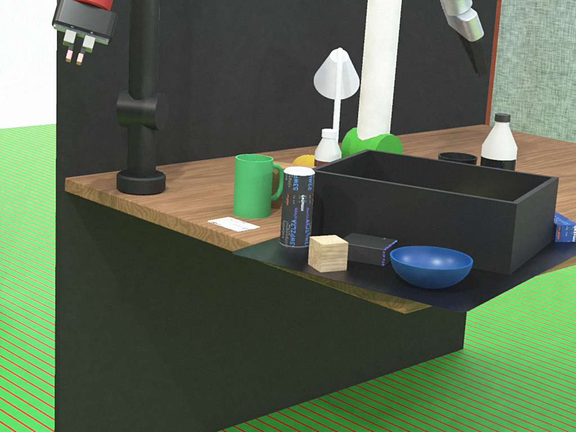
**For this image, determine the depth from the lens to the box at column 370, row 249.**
192 centimetres

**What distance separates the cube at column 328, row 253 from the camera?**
186 centimetres

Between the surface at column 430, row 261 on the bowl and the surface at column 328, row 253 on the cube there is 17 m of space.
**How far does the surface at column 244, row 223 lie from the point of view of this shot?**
214 centimetres

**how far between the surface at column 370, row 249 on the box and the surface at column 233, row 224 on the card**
32 centimetres

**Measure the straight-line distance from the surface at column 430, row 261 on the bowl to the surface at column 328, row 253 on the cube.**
I think there's been a mix-up: it looks like 17 centimetres, not 17 m.

